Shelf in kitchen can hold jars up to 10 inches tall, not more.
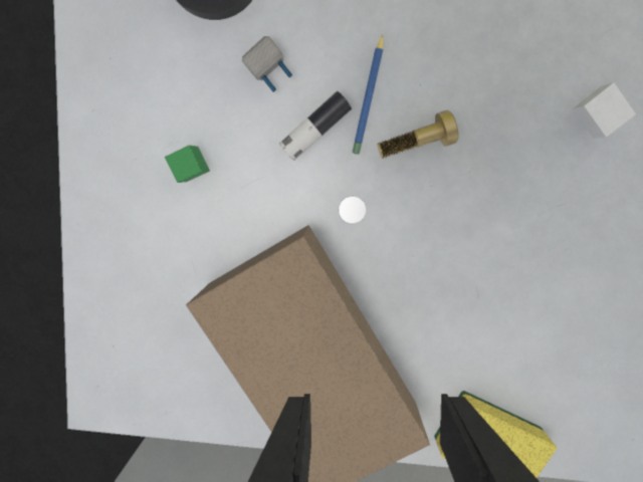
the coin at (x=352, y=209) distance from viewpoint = 15 inches
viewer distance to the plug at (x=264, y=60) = 14 inches
